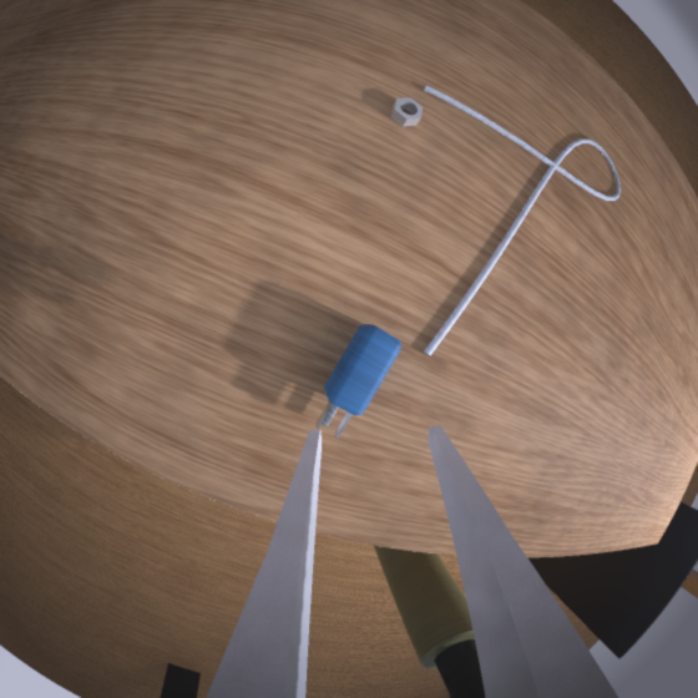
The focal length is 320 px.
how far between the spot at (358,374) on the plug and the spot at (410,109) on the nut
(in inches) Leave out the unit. 7.4
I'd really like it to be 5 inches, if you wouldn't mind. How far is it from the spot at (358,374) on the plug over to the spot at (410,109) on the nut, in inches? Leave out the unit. 7.4
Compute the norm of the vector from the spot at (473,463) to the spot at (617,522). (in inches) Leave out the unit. 13.4
